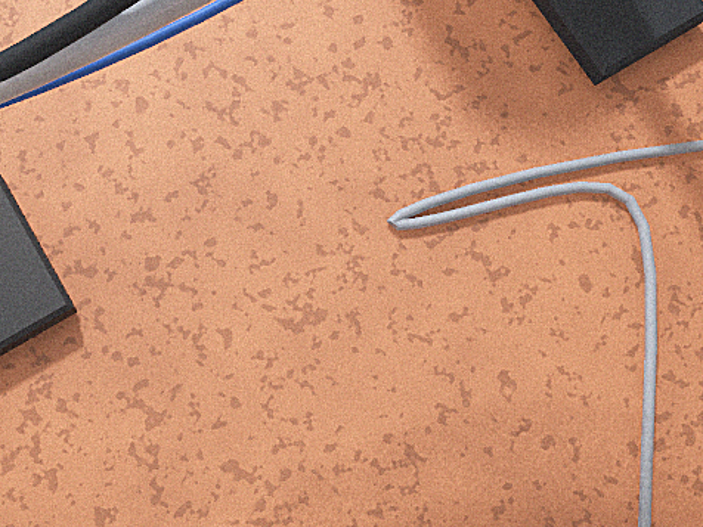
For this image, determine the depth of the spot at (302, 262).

I'd say 428 millimetres.

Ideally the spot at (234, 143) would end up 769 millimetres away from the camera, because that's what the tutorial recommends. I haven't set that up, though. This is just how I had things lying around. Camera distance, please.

Approximately 436 millimetres.

